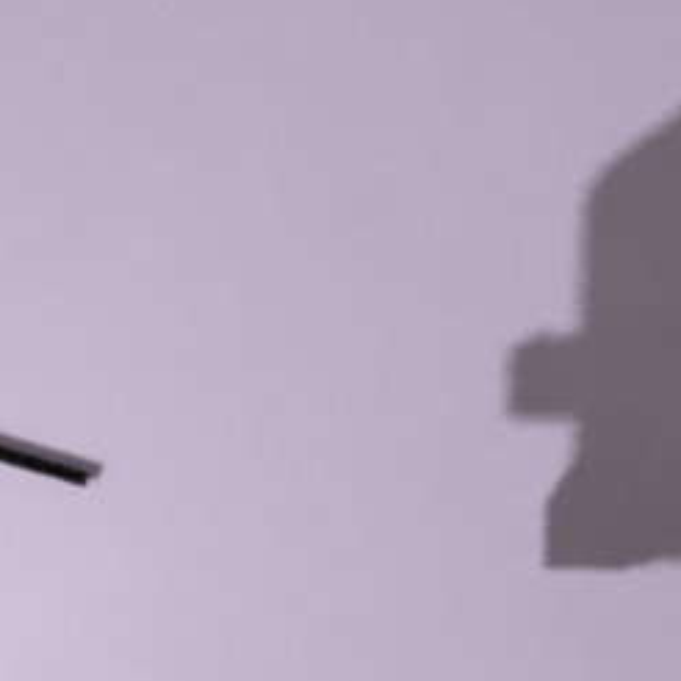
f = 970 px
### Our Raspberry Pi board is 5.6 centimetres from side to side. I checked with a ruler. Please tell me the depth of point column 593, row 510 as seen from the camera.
Roughly 16.6 centimetres

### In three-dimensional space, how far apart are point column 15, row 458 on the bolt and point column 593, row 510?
Roughly 9.9 centimetres

